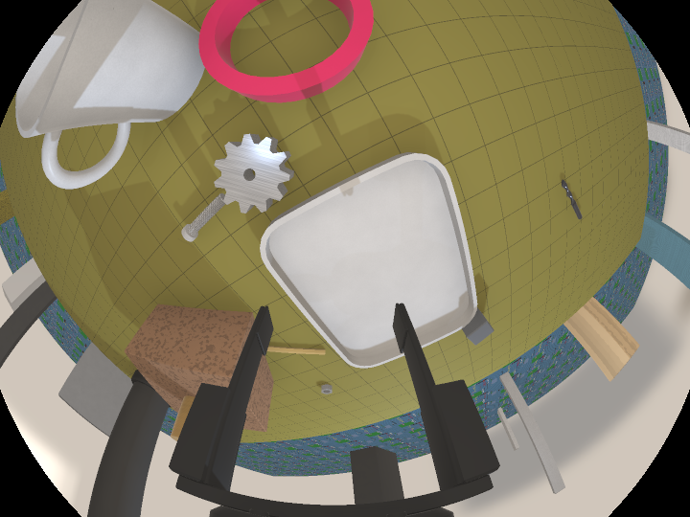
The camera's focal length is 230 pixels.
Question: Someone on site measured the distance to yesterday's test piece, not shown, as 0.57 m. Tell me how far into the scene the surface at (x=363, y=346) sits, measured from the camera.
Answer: About 0.208 m

